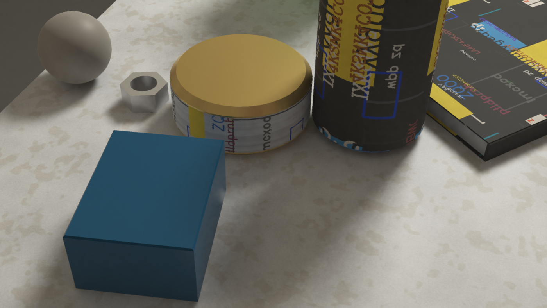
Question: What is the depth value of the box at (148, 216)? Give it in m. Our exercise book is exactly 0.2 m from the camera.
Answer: 0.32 m

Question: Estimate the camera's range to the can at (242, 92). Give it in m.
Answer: 0.4 m

